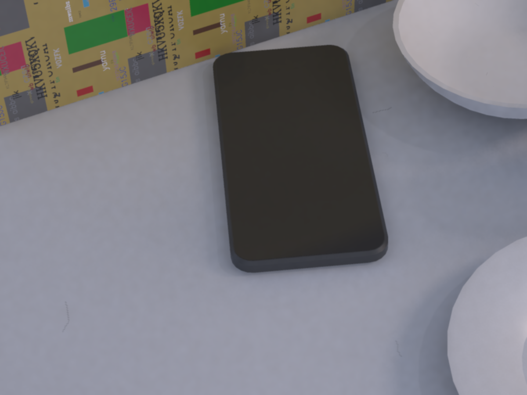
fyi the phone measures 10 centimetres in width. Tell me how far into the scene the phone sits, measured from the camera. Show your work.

Actual size = 10.0 cm, as given
Edge pixels: (221, 165), (369, 151)
Size in the image = sqrt((369 - 221)**2 + (165 - 151)**2) = 149 px
Focal length ~ 1200 px
Depth = focal length * actual size / size in the image = 1200 * 10.0 / 149 = 80.5 cm
